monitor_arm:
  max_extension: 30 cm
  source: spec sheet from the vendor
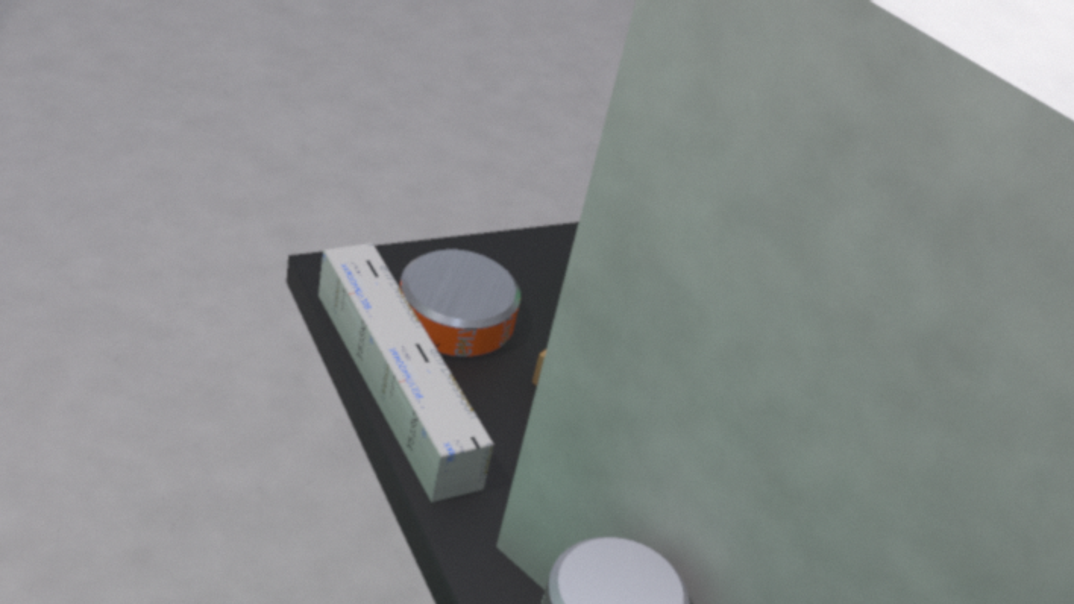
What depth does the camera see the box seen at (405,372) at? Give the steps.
True size ≈ 5.1 cm
Edge pixels: (370, 387), (435, 352)
Size in the image = sqrt((435 - 370)^2 + (387 - 352)^2) = 74 px
Focal length ≈ 1360 px
Depth = focal length * true size / size in the image = 1360 * 5.1 / 74 = 93.7 cm
